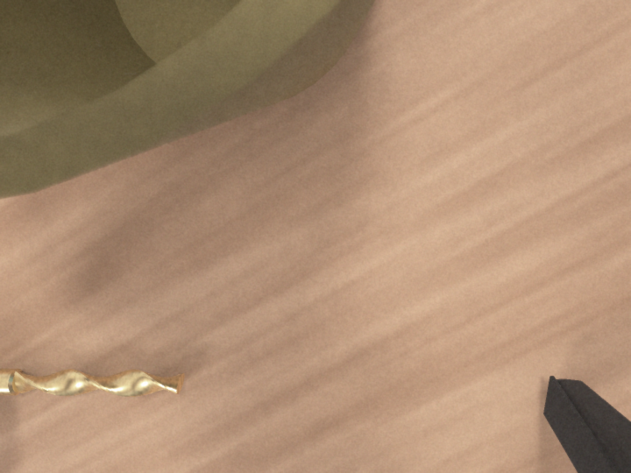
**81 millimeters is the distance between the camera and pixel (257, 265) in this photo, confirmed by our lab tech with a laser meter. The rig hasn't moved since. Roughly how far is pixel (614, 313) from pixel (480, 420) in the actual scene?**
Straight line: 24 millimeters.

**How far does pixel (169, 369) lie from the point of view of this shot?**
Depth: 85 millimeters.

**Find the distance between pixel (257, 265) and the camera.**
I'll go with the given 81 millimeters.

